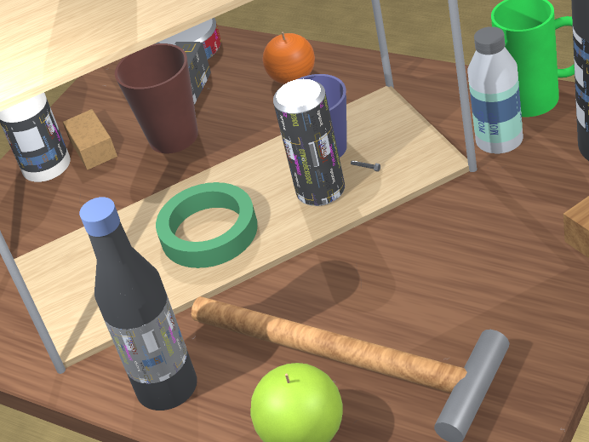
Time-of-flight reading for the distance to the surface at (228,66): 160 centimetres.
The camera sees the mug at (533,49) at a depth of 135.8 centimetres.
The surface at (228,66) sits 160 centimetres from the camera.
